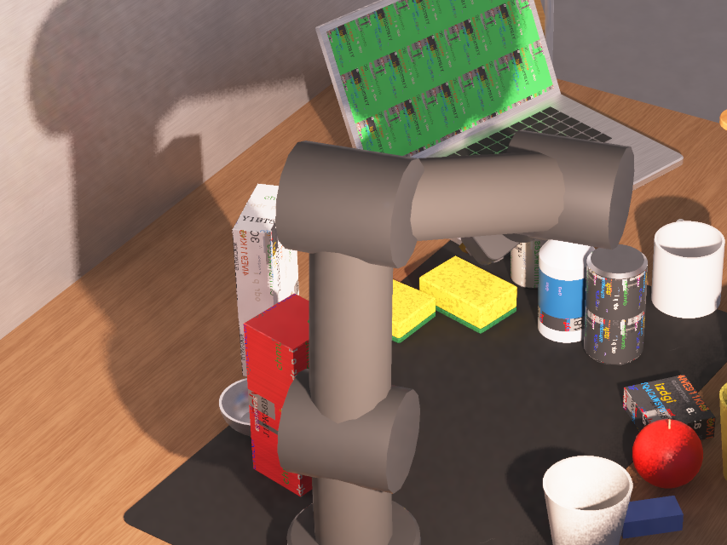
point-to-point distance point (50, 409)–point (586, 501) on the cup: 0.6 metres
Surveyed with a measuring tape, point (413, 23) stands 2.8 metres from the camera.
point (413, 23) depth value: 2.8 metres
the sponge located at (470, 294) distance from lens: 2.5 metres
